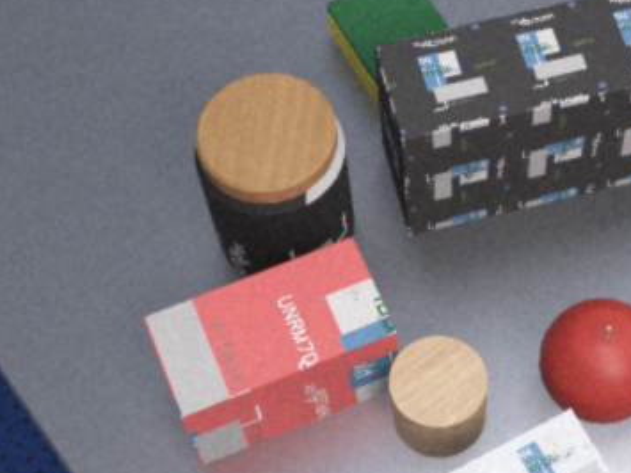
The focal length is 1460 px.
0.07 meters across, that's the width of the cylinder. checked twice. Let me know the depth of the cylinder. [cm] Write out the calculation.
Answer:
True span ≈ 7.0 cm, as given
Edge pixels: (391, 397), (486, 397)
Apparent span = 486 - 391 = 95 px
Distance from the camera = focal length × true span / apparent span = 1460 × 7.0 / 95 = 107.6 cm
